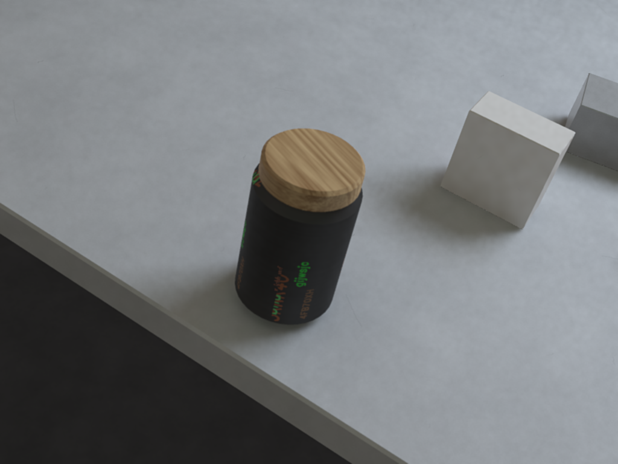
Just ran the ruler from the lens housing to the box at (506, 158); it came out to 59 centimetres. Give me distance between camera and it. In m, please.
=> 0.59
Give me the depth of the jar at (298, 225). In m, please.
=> 0.439
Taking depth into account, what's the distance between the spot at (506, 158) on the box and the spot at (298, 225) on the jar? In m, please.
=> 0.219
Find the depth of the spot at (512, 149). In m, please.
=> 0.583
